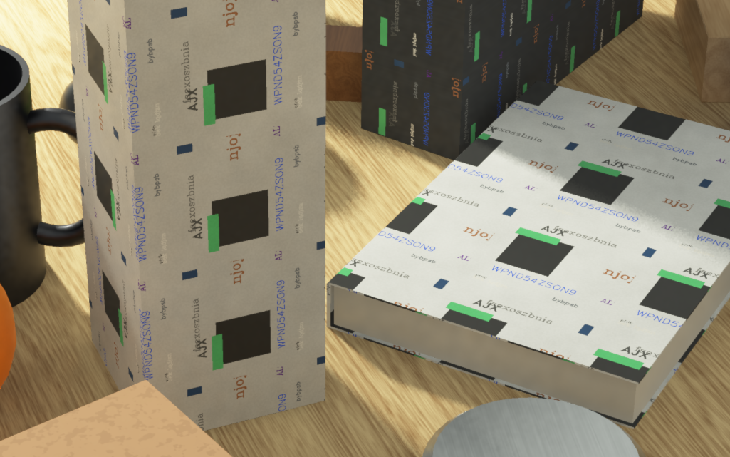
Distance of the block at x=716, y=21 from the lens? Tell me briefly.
That's 106.4 centimetres.
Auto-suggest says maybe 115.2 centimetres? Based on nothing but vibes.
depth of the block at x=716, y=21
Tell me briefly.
Depth: 106.4 centimetres.
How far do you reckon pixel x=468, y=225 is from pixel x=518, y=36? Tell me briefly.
Around 14.4 centimetres, point to point.
